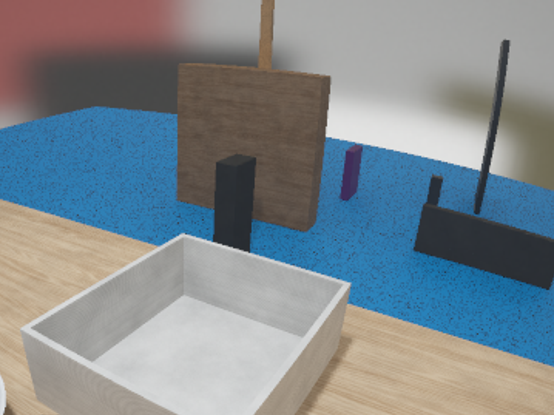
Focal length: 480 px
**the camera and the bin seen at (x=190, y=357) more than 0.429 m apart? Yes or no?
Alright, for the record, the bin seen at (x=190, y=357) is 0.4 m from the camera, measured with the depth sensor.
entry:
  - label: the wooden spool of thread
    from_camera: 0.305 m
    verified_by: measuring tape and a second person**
no

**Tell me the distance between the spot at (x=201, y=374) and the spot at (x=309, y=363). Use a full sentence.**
Measured point to point, the spot at (x=201, y=374) and the spot at (x=309, y=363) are 0.098 m apart.

